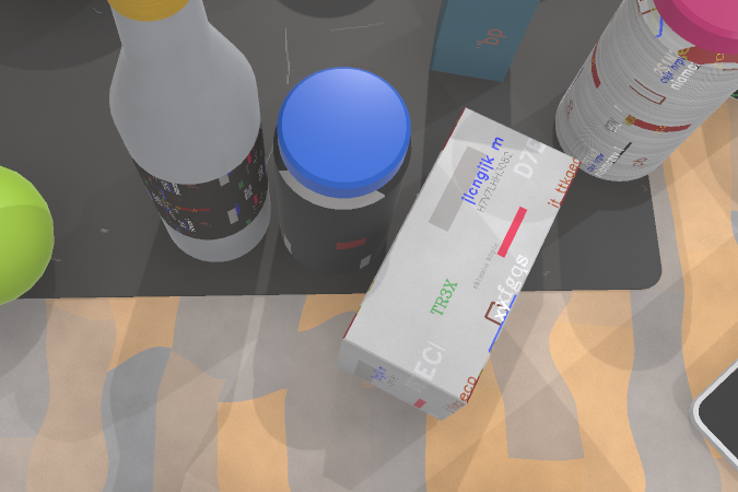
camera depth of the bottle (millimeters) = 303
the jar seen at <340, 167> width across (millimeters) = 56
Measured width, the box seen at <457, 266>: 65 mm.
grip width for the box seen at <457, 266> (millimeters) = 65
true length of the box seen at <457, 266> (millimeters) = 153
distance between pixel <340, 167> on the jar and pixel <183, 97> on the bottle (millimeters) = 77
